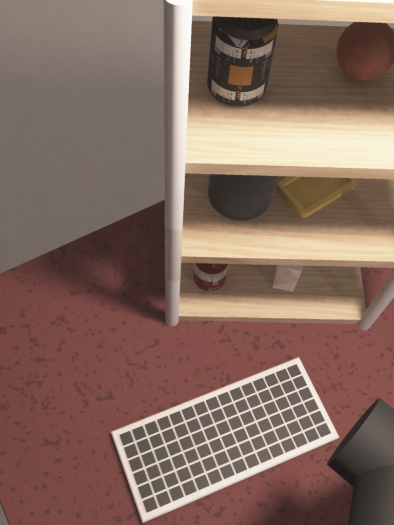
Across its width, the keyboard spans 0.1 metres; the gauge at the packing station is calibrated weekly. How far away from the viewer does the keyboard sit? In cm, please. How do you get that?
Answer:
True size ≈ 10.0 cm (given)
Edge pixels: (204, 395), (241, 480)
Apparent size = √((241 - 204)² + (480 - 395)²) = 93 px
Focal length ≈ 630 px
Depth = focal length · true size / apparent size = 630 · 10.0 / 93 = 67.7 cm
